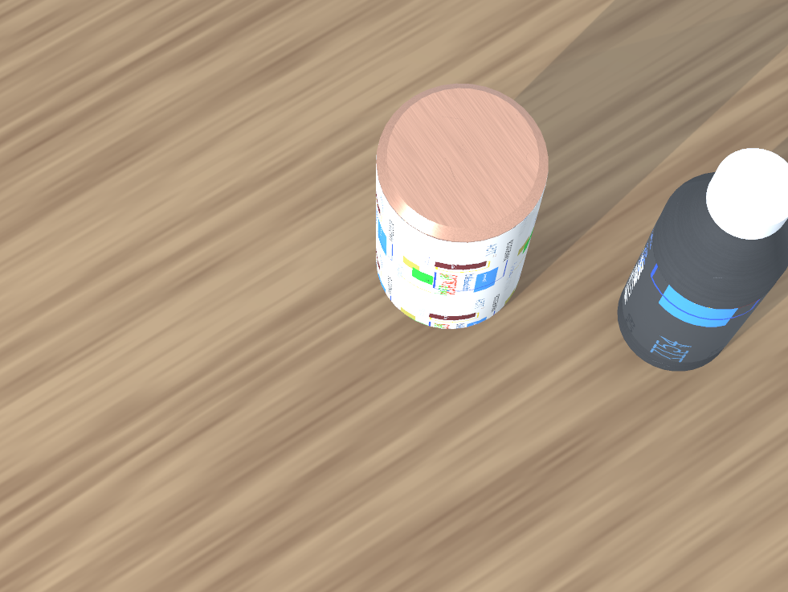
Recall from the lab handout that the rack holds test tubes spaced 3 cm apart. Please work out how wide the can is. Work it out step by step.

Depth ~ 57.0 cm
Opposite edges: (376, 206), (539, 206)
Apparent size = 539 - 376 = 163 px
Focal length ~ 1480 px
Physical size = depth * apparent size / focal length = 57.0 * 163 / 1480 = 6.3 cm
